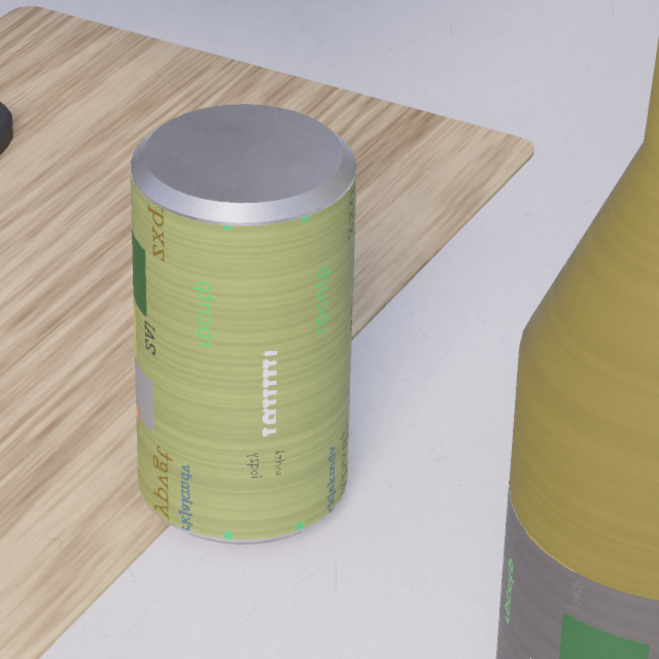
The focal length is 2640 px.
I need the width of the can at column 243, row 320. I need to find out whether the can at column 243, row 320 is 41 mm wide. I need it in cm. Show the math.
Depth ≈ 78.4 cm
Opposite edges: (134, 324), (351, 324)
Size in the image = 351 − 134 = 217 px
Real size = depth × size in the image / focal length = 78.4 × 217 / 2640 = 6.4 cm
